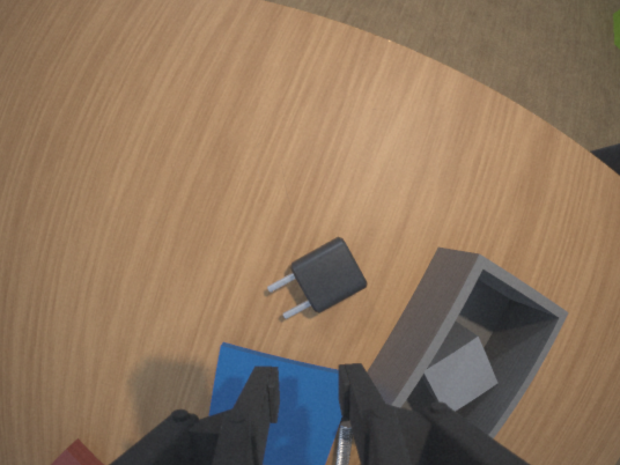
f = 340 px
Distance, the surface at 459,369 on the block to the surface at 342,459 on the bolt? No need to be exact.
Roughly 0.11 meters

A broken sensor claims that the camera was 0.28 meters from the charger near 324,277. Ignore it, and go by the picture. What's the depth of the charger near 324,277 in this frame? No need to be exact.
Roughly 0.19 meters

